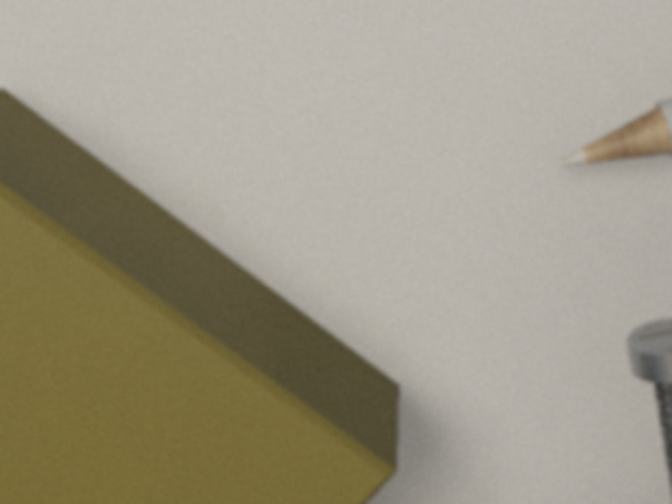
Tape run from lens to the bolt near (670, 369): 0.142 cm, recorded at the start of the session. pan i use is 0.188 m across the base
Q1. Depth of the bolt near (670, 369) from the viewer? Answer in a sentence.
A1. That 0.142 cm doesn't fit this picture. I'd estimate 0.142 m.

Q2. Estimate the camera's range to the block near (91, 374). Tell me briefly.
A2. Looks like 0.129 m.

